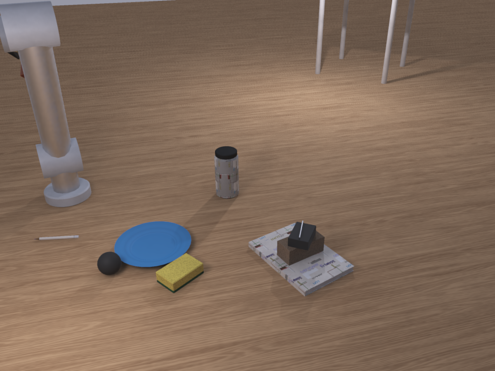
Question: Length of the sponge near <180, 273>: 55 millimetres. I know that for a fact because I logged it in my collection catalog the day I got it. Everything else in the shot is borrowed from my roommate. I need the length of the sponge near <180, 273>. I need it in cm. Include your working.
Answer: Real size ≈ 5.5 cm, as given
No estimate is needed, so the answer is 5.5 cm.
